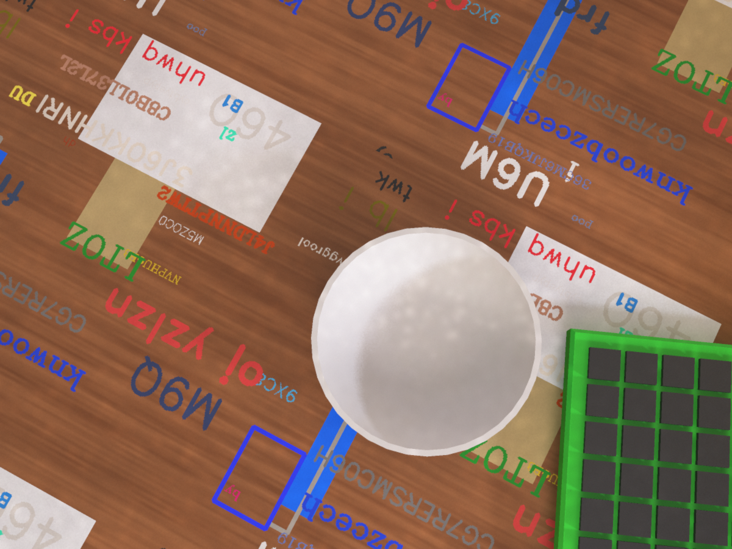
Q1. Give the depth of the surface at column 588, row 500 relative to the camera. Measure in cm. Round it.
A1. 45 centimetres

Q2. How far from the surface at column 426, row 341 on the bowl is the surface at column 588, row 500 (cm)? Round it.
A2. 11 centimetres

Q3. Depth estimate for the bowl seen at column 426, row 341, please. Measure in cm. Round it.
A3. 48 centimetres

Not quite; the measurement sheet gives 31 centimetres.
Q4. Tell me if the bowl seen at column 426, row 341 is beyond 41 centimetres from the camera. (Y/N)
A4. N

